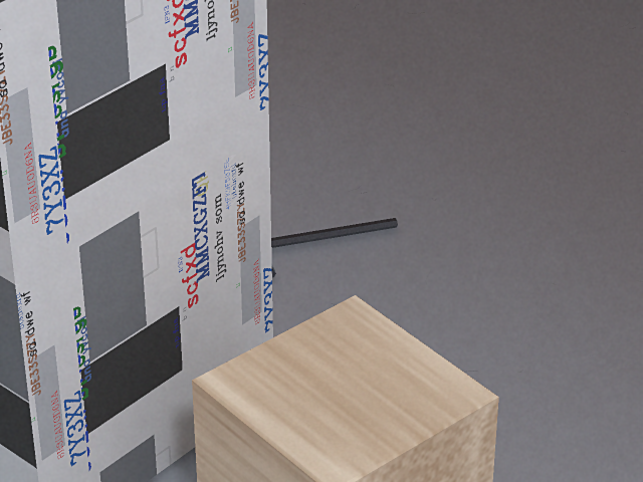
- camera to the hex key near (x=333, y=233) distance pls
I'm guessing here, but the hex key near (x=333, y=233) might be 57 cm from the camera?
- 64 cm
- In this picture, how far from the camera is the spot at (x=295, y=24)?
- 76 cm
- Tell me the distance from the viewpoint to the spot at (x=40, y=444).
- 50 cm
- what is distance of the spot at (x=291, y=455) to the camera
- 47 cm
